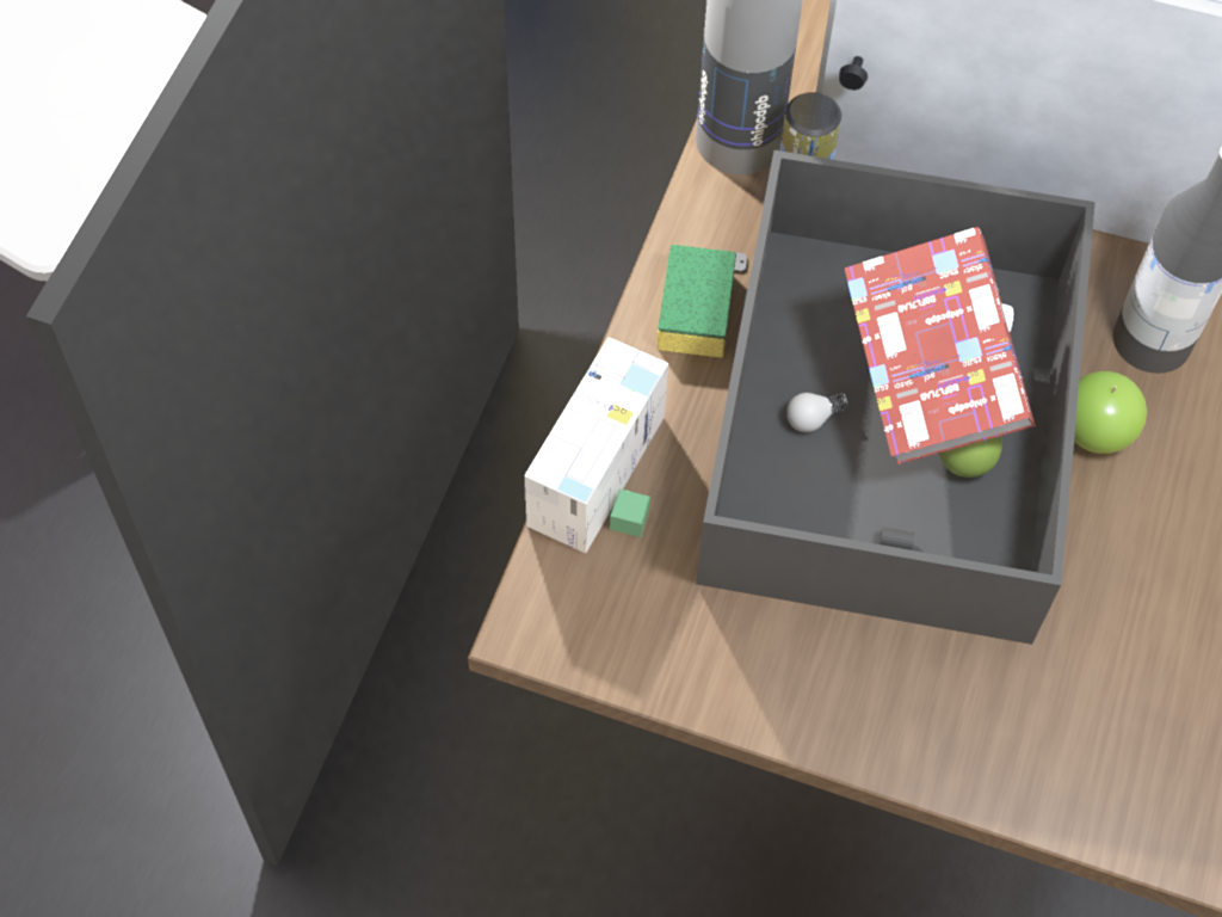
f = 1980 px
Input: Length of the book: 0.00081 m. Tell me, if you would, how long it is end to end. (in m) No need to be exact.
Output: That 0.00081 m doesn't fit this picture. I'd estimate 0.2 m.
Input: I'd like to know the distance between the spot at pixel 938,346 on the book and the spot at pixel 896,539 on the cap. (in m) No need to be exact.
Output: Around 0.2 m, point to point.
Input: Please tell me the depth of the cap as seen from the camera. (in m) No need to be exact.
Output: It's 1.8 m away.
